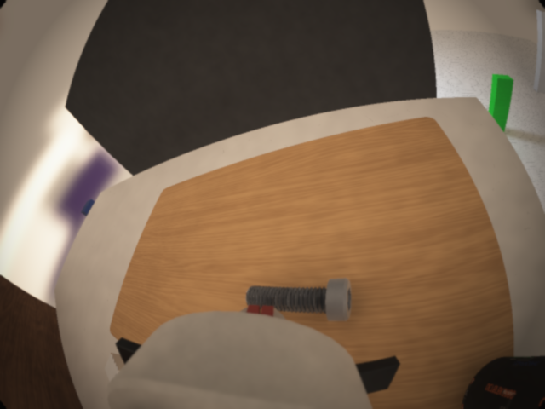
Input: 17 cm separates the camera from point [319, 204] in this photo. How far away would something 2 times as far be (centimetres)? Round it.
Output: 34 cm
